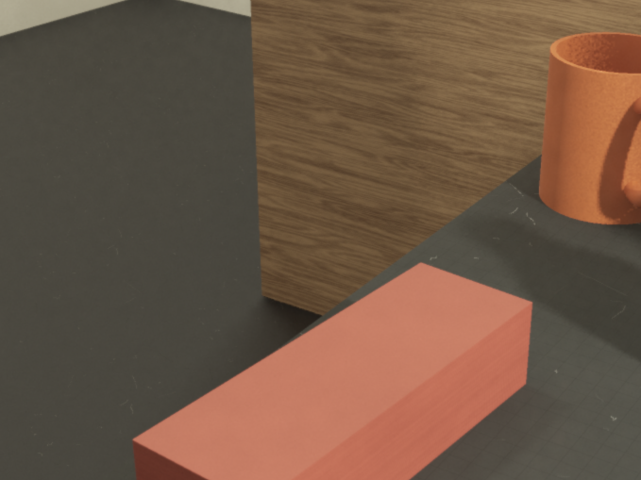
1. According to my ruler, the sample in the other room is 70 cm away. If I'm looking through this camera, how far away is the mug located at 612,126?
65.3 cm
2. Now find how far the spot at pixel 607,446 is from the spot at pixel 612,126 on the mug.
22.2 cm
